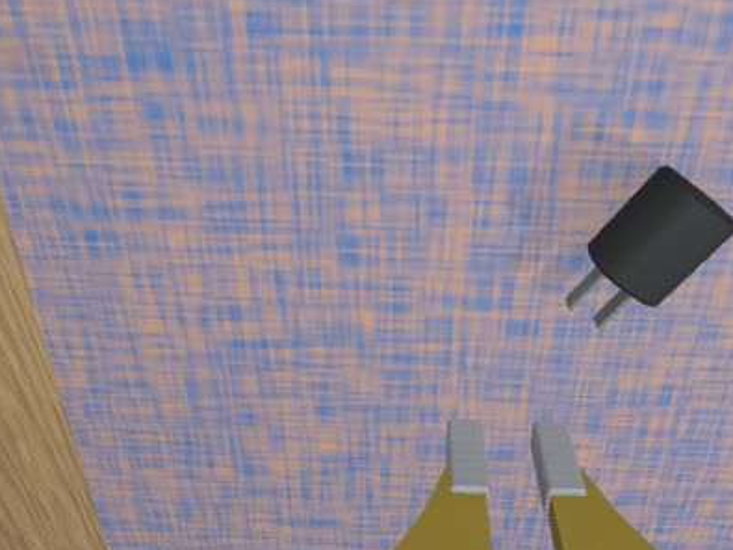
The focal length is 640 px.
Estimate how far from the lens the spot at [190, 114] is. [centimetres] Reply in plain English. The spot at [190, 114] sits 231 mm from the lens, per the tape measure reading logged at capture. 23.1 cm from the camera.
